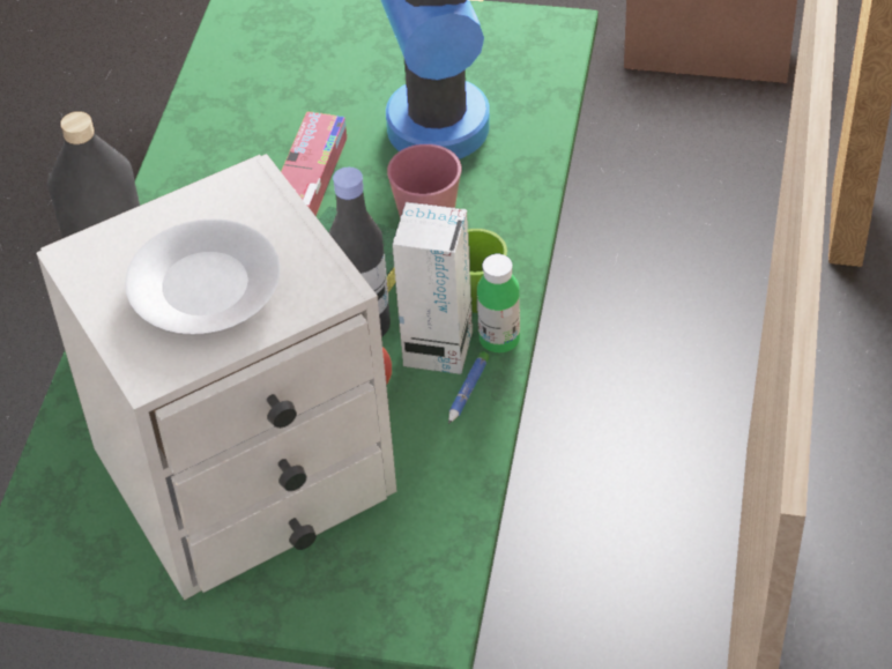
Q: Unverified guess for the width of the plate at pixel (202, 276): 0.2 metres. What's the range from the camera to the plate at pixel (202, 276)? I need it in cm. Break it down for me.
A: Physical span ≈ 14.2 cm
Edge pixels: (126, 291), (278, 260)
Span in the image = sqrt((278 - 126)^2 + (291 - 260)^2) = 155 px
Focal length ≈ 1850 px
Distance from the camera = focal length * physical span / span in the image = 1850 * 14.2 / 155 = 169.5 cm
